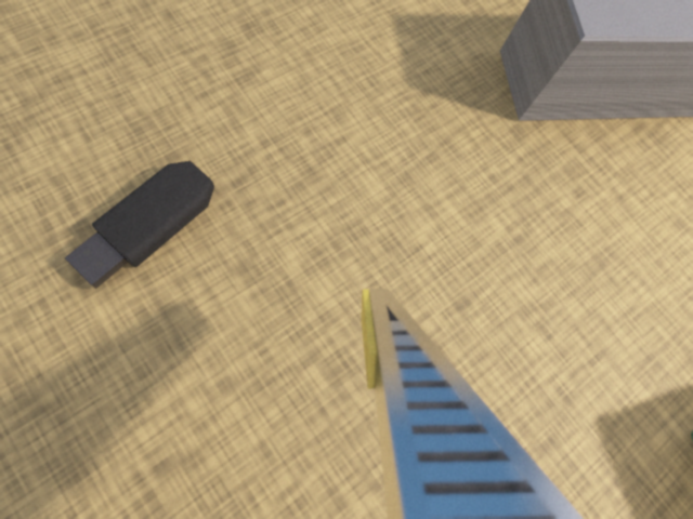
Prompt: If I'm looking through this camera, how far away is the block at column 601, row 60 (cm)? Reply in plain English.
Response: Estimated at 16.5 cm.

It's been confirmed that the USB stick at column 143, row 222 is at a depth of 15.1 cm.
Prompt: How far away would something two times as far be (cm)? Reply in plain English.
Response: Going by the figure you gave, it's 30.2 cm.

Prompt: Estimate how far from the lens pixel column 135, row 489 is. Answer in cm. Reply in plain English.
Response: That's 13.5 cm.

